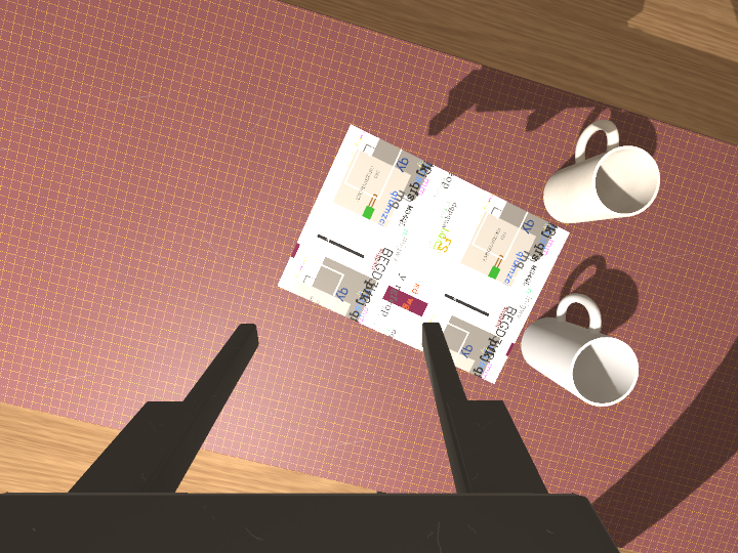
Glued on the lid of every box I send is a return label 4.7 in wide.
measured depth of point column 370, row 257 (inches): 17
